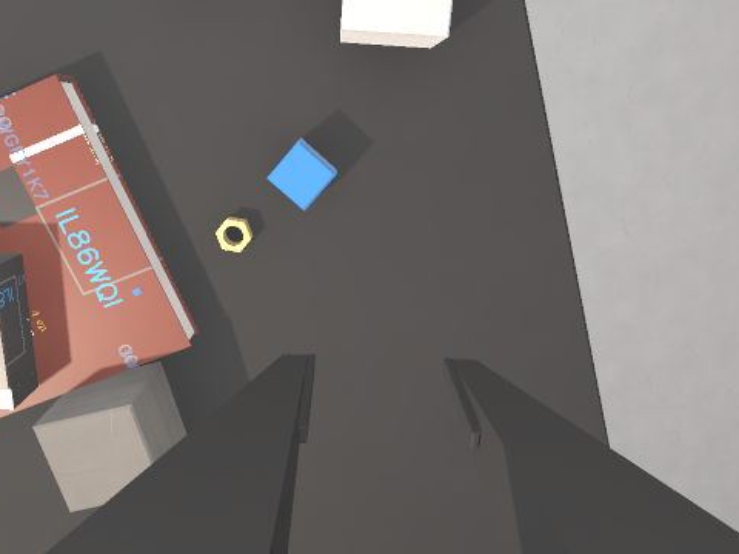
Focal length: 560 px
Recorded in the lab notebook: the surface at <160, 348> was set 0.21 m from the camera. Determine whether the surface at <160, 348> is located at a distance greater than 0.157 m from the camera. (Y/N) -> Y.
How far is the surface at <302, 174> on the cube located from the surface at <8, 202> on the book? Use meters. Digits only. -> 0.105
